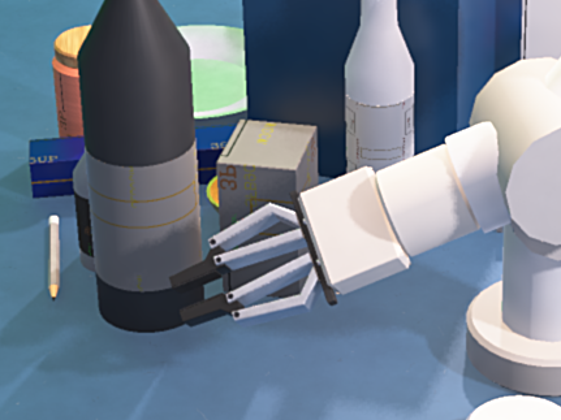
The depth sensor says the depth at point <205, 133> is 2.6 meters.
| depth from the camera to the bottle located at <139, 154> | 2.19 meters |
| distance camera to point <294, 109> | 2.56 meters |
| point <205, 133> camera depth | 2.6 meters |
